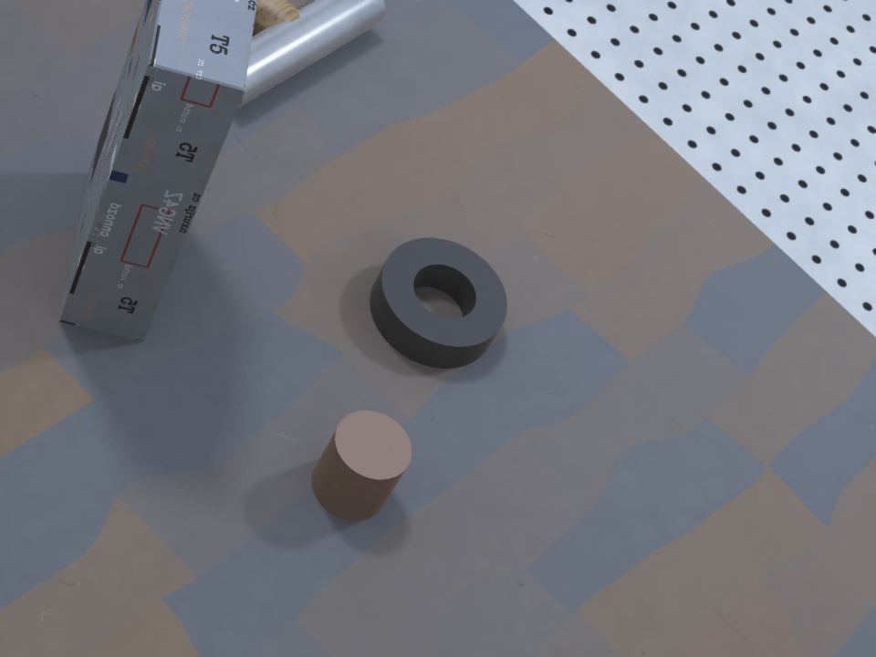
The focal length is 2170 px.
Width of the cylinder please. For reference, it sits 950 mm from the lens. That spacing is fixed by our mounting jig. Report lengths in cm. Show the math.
Distance = 95.0 cm (your figure)
Endpoints: (327, 446), (395, 485)
Apparent size = sqrt((395 - 327)^2 + (485 - 446)^2) = 78 px
Real size = distance * apparent size / focal length = 95.0 * 78 / 2170 = 3.4 cm
